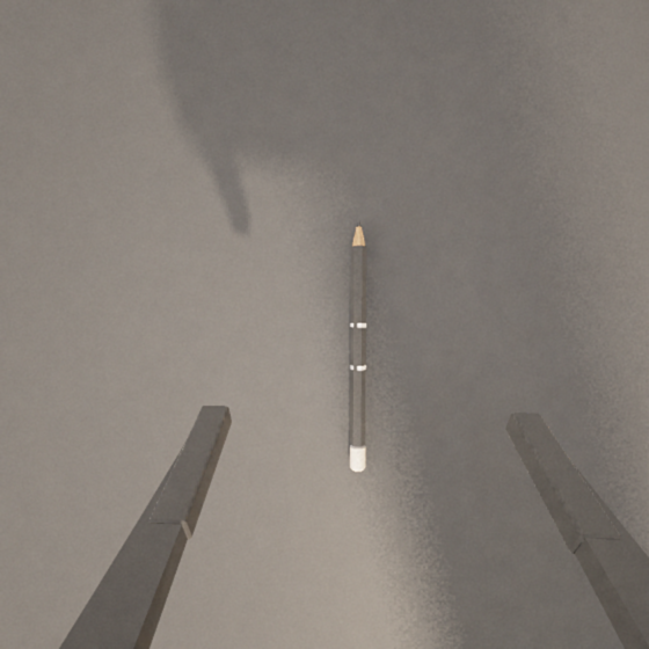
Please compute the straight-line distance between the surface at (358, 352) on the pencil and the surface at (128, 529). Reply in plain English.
Around 15.7 cm, point to point.
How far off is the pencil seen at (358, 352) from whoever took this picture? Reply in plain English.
I'd estimate 15.3 cm.
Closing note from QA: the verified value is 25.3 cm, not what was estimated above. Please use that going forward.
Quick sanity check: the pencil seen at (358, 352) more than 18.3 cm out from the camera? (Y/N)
Y
